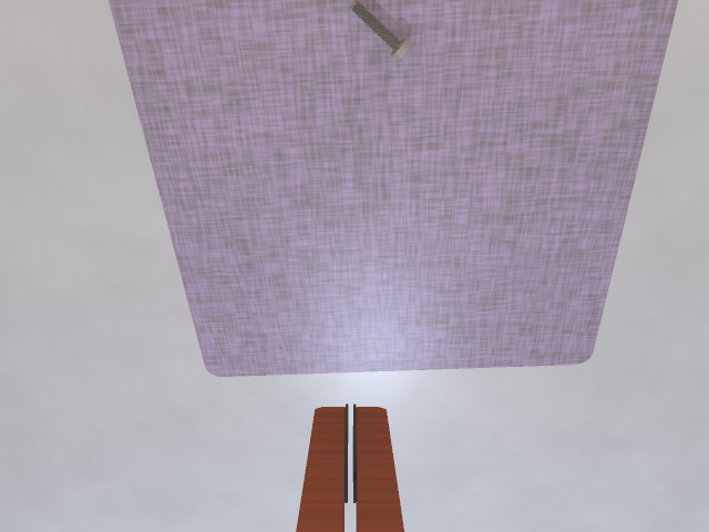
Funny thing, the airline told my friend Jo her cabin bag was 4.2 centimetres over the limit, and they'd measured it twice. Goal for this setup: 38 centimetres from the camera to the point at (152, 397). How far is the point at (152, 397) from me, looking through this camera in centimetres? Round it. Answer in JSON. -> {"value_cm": 37}
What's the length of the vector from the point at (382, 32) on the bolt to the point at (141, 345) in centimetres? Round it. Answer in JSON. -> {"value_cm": 23}
